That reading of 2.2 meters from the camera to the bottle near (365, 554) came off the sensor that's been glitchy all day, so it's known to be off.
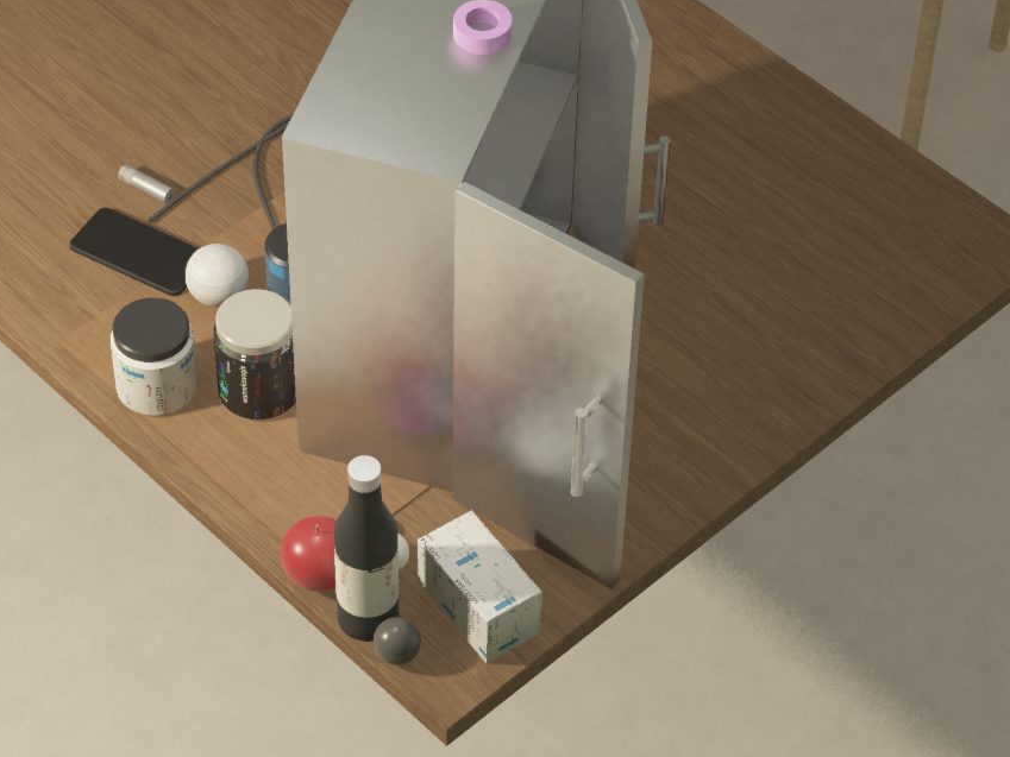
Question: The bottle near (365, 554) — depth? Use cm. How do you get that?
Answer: Real span ≈ 5.9 cm
Endpoints: (334, 548), (397, 547)
Span in the image = √((397 - 334)² + (548 - 547)²) = 63 px
Focal length ≈ 3000 px
Distance from the camera = focal length · real span / span in the image = 3000 · 5.9 / 63 = 281.0 cm
